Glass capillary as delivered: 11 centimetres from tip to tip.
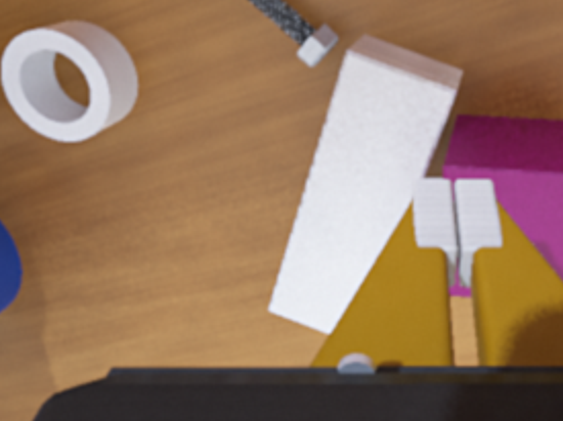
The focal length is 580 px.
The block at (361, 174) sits 22 centimetres from the camera.
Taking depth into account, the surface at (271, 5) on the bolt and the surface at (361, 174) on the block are 7 centimetres apart.
